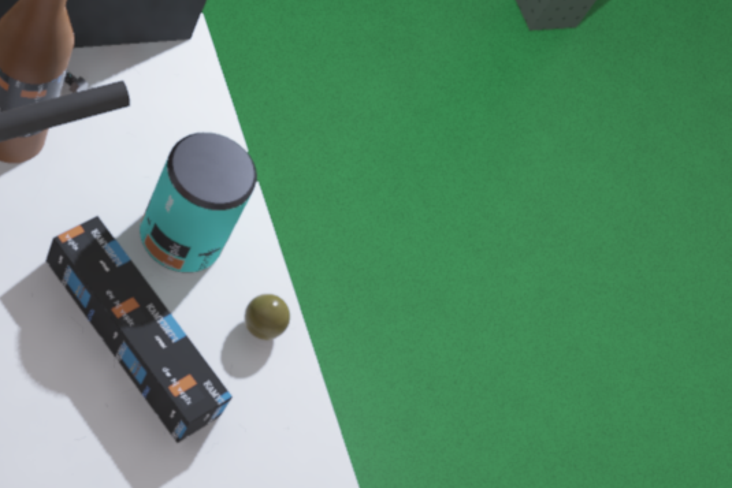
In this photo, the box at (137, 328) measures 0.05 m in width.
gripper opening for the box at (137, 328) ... 0.05 m.
